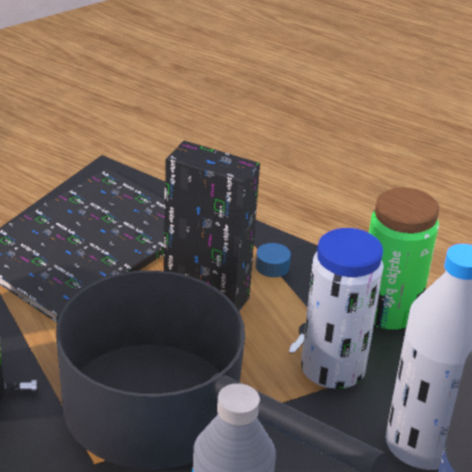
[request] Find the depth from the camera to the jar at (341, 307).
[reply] 106.1 cm.
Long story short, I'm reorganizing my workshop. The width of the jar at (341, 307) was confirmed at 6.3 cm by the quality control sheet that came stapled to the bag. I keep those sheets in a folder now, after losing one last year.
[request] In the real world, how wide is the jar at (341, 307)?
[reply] 6.3 cm.
